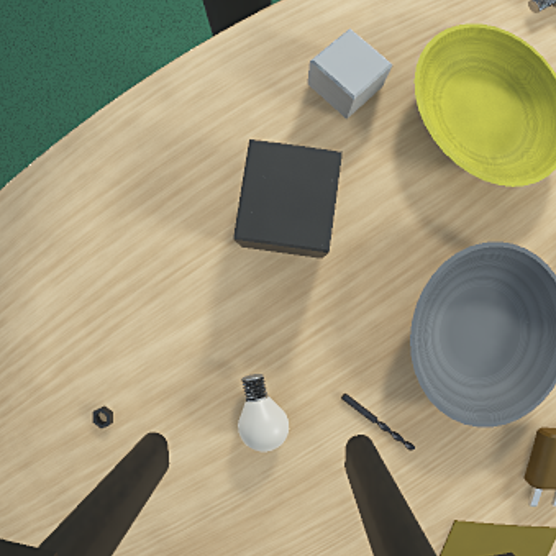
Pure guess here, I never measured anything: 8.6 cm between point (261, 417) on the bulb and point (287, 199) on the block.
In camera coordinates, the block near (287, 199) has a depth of 23 cm.
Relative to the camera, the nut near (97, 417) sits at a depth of 27.6 cm.
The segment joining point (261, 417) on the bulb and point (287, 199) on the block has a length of 12.3 cm.
